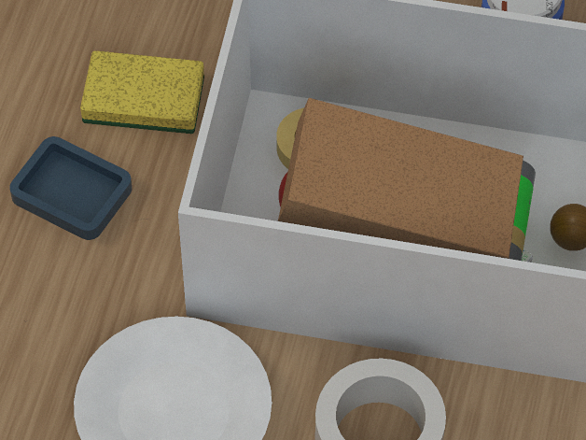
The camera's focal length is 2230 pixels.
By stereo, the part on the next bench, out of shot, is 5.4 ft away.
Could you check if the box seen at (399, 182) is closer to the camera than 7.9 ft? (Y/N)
Y

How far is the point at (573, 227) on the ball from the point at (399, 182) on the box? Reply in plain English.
Around 0.6 ft, point to point.

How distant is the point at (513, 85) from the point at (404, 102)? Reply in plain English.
It comes to 0.4 ft.

